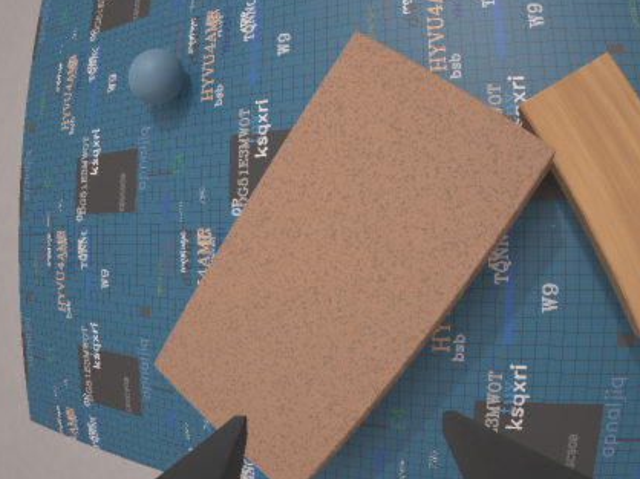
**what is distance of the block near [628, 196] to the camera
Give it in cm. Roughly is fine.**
22 cm

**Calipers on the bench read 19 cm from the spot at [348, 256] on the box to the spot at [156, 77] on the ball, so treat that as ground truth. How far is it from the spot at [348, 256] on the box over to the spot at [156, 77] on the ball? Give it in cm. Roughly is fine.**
19 cm

